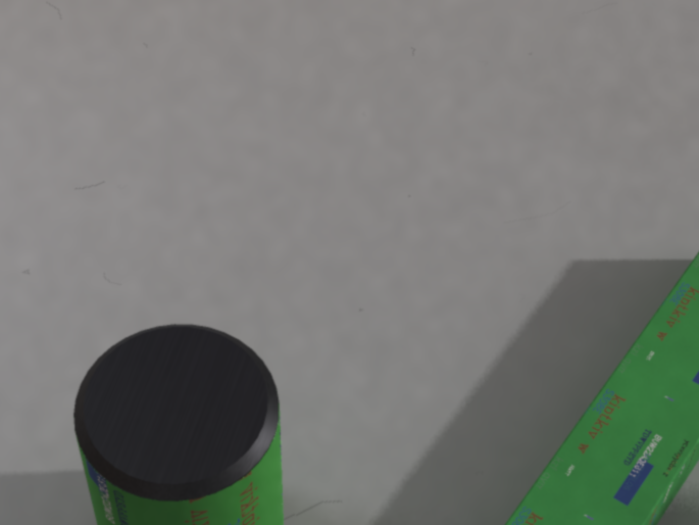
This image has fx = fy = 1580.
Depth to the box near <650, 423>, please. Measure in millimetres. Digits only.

642

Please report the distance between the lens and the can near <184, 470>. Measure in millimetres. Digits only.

543

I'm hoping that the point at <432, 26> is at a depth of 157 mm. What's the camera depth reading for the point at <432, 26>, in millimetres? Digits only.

830

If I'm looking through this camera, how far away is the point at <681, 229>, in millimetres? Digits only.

751

